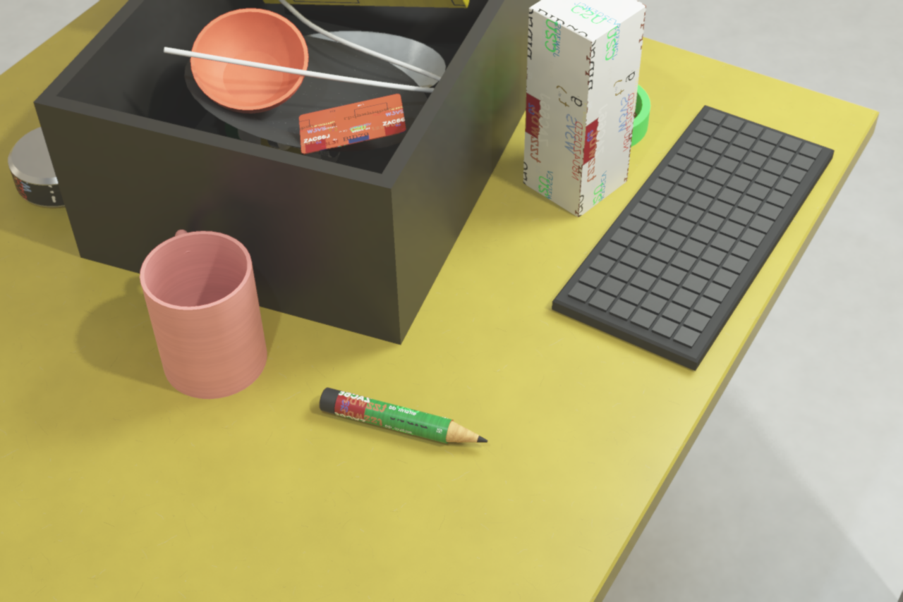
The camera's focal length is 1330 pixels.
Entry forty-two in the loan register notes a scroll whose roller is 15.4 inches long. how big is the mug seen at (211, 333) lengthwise 5.1 inches
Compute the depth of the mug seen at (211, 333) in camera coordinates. 39.1 inches
